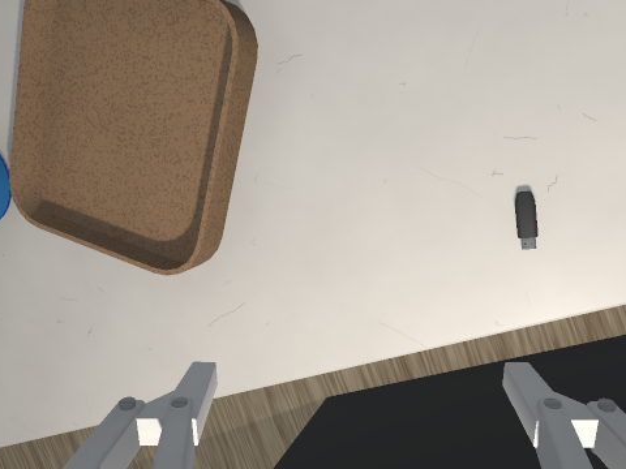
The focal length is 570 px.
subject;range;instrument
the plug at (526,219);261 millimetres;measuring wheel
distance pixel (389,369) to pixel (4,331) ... 644 millimetres.
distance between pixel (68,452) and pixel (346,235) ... 1174 millimetres.
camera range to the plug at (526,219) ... 261 millimetres.
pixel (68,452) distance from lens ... 1226 millimetres.
